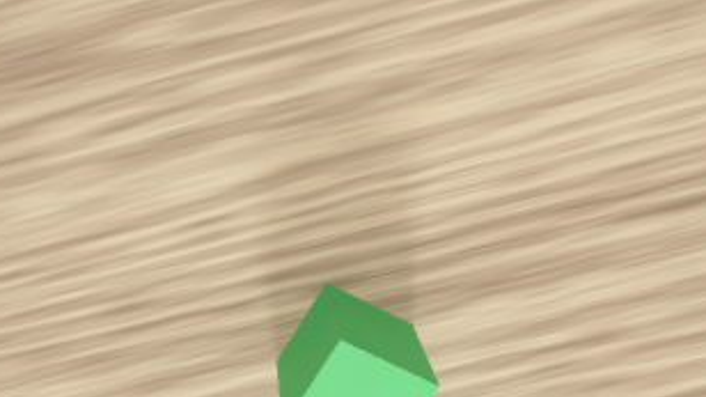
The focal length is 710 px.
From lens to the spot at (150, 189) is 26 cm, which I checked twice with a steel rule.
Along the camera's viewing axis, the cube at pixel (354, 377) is 25.4 cm out.
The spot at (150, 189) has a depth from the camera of 26 cm.
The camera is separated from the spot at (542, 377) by 31.8 cm.
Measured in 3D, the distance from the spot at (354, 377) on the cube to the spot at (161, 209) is 9.3 cm.
